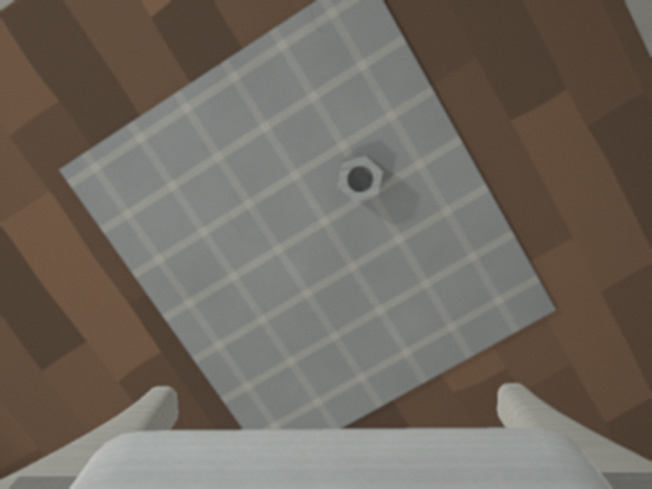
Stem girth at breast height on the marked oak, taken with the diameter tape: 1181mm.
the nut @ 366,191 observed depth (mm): 383
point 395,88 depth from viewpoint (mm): 382
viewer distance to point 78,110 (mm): 389
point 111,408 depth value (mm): 436
